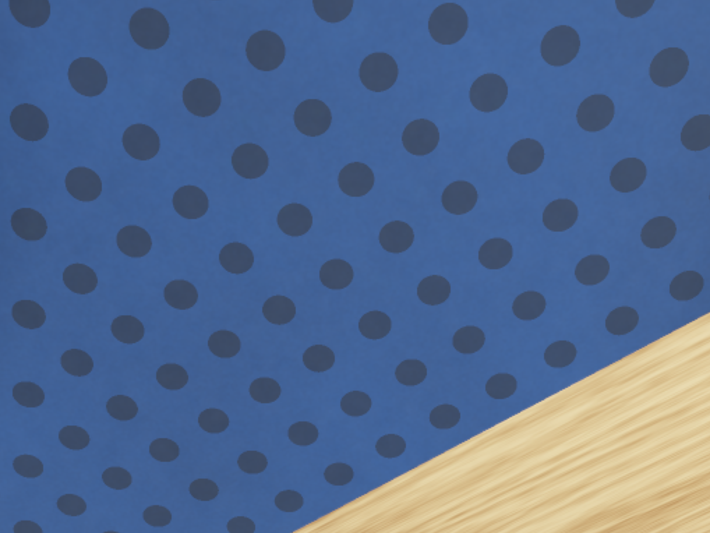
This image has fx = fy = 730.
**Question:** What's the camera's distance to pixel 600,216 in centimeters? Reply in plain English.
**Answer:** About 10.3 centimetres.

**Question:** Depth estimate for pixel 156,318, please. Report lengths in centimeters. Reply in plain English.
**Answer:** Pixel 156,318 sits about 10.8 centimetres away.

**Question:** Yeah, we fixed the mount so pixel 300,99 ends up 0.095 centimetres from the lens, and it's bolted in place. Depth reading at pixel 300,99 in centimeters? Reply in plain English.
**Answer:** About 9.5 centimetres, going by the photo. Is 0.095 centimetres a typo?

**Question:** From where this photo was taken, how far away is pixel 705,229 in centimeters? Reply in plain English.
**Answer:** Depth: 10.5 centimetres.

